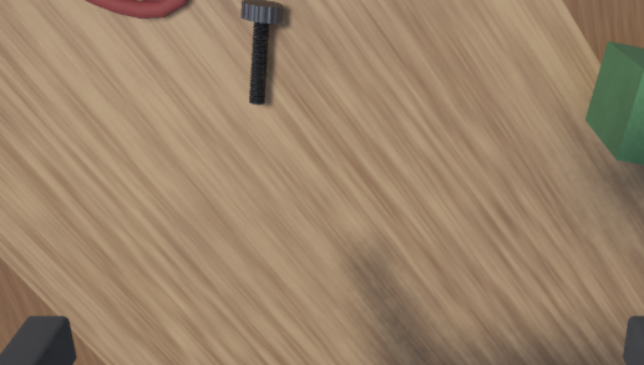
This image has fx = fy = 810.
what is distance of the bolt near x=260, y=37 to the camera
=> 0.292 m
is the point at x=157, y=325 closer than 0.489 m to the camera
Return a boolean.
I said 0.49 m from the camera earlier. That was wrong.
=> true
